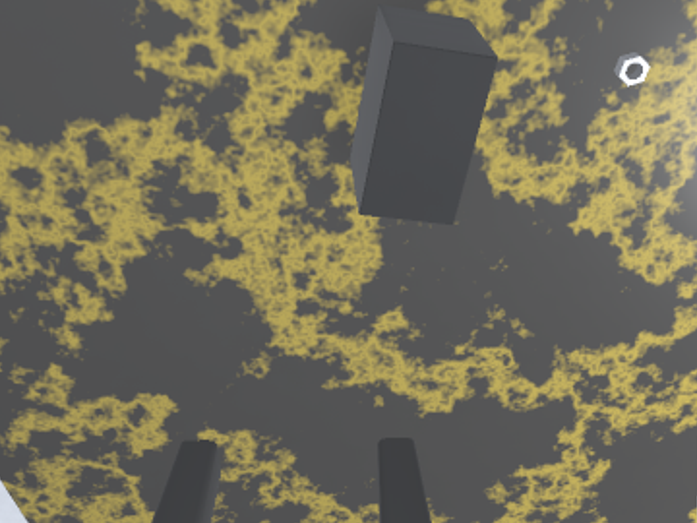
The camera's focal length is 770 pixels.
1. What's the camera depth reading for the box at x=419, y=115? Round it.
I'd say 37cm.
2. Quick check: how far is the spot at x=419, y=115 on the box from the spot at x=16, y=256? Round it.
About 28cm apart.
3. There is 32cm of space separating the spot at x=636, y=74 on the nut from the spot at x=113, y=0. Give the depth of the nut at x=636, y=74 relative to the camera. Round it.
The depth is 47cm.
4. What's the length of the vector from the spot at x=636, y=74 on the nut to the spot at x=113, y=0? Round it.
According to the information above, 32cm.
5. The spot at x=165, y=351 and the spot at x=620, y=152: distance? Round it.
35cm
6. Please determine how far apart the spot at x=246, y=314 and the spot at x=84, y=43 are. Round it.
22cm
